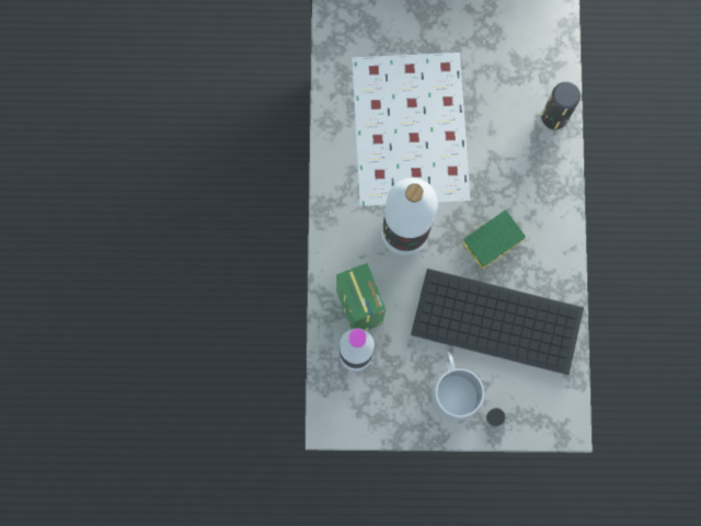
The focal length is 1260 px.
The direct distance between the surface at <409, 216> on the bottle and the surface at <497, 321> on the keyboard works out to 0.3 metres.
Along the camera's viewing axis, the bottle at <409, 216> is 2.1 metres out.
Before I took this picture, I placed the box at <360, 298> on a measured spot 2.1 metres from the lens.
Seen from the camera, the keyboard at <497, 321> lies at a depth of 2.2 metres.
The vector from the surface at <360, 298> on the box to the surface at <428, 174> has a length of 0.3 metres.
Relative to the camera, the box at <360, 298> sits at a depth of 2.1 metres.
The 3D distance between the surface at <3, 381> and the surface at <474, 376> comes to 1.4 metres.
